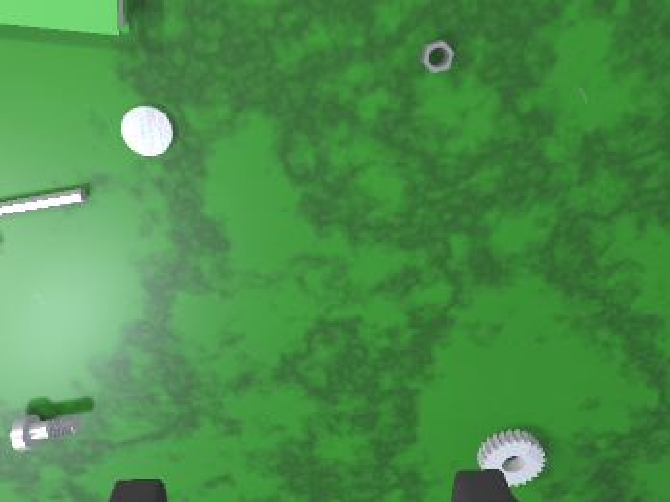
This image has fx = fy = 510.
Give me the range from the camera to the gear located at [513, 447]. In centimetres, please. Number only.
26.4
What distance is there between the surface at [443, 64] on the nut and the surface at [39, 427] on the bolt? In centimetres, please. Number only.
23.8
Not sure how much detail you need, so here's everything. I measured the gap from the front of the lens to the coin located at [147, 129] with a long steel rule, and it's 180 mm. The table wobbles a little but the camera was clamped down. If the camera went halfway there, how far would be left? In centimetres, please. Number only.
9
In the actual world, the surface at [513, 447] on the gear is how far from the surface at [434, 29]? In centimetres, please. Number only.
19.6
